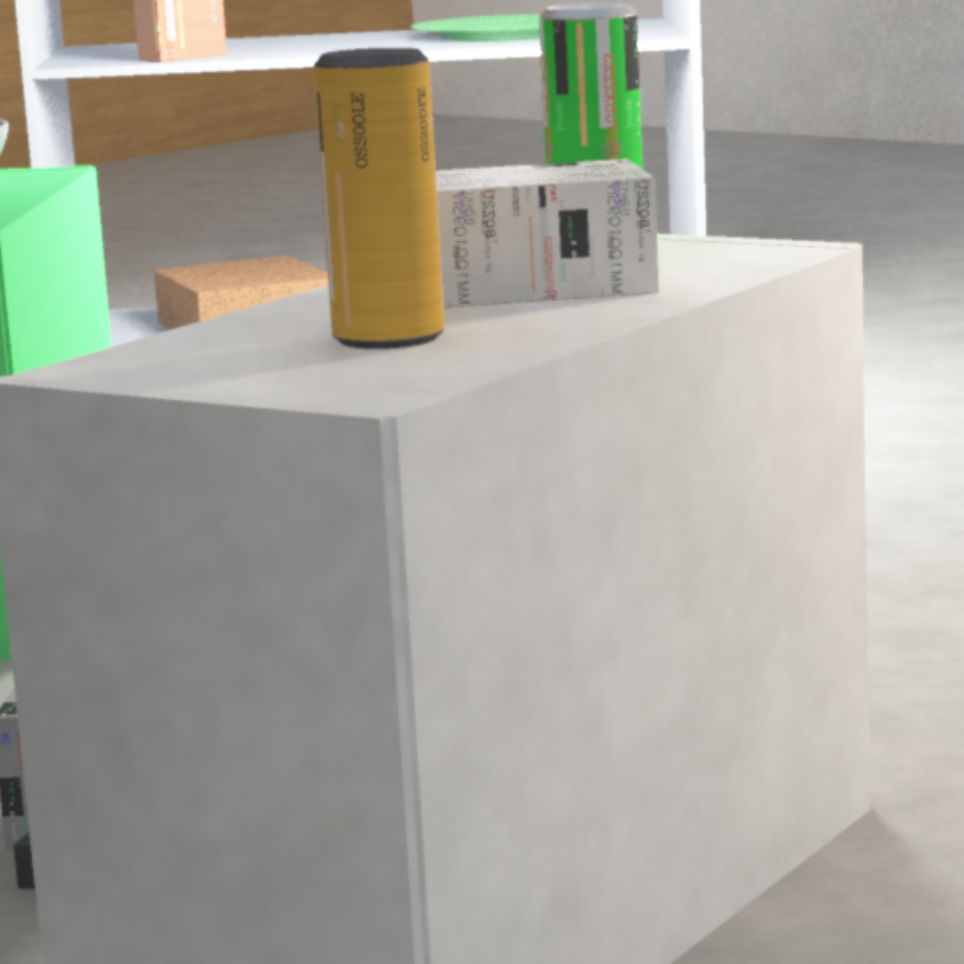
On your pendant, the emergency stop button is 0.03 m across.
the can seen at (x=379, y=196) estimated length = 0.14 m
